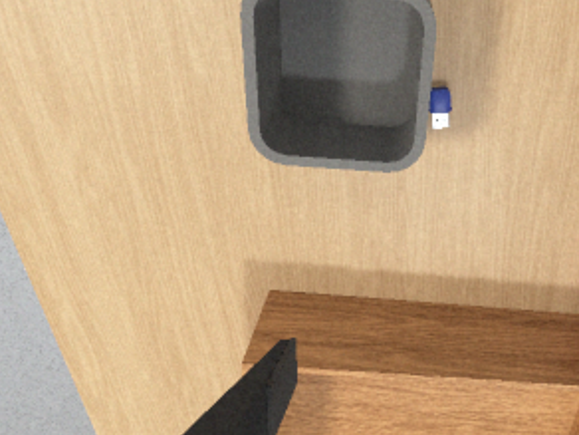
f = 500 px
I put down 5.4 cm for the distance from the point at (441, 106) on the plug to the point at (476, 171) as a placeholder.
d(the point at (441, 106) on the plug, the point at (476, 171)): 6.5 cm.
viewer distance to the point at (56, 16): 36.9 cm.
